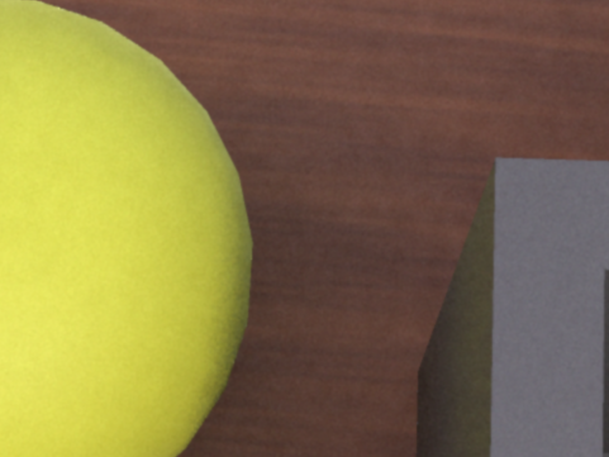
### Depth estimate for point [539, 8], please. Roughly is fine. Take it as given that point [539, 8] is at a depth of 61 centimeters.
61 centimeters.

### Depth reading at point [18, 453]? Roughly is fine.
~53 centimeters.

